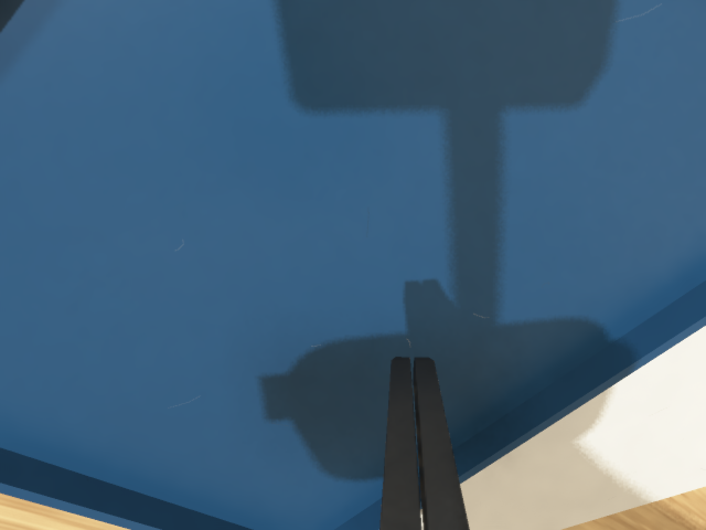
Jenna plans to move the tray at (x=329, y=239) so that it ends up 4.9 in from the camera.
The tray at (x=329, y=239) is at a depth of 6.3 in.
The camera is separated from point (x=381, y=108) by 5.5 in.
